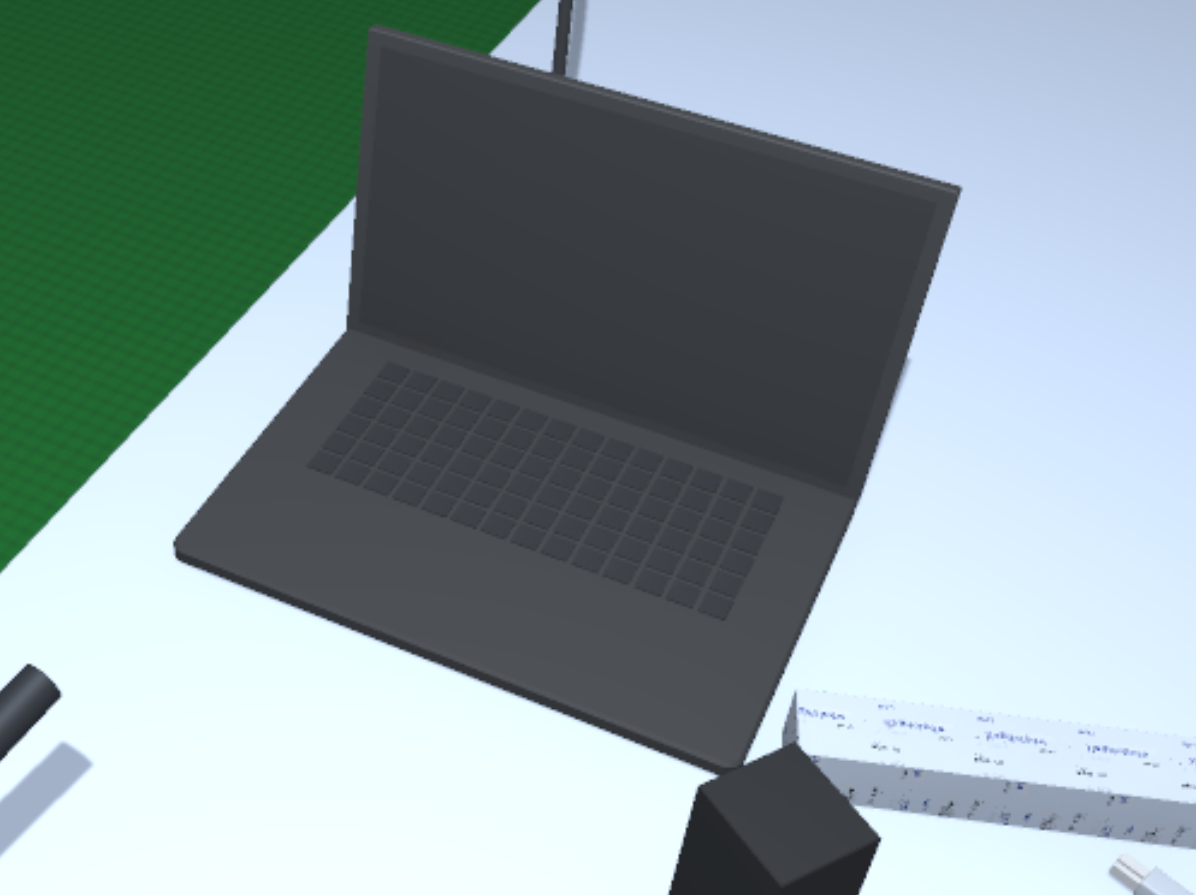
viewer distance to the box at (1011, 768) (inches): 34.8
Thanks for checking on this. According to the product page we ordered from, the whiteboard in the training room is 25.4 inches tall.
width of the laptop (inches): 13.4
